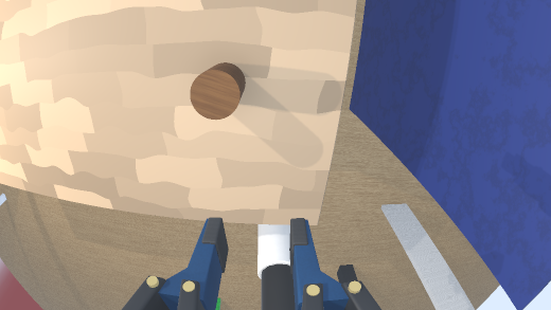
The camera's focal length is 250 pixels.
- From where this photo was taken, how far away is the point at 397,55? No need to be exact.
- 75 cm
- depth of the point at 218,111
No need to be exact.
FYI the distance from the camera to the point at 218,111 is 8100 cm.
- Roughly 27 cm. The 8100 cm figure must have the wrong number or unit.
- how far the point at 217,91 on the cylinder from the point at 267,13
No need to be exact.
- 13 cm
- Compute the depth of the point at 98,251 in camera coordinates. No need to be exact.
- 175 cm
